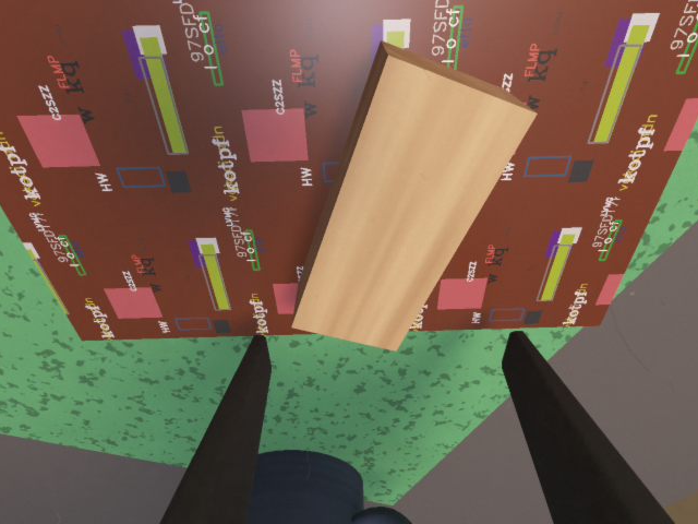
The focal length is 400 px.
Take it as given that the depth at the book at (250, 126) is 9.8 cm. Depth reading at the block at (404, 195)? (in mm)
~88 millimetres
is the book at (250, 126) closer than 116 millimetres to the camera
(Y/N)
Y
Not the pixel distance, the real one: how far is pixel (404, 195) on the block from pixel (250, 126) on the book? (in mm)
~42 millimetres
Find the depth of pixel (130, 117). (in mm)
~97 millimetres
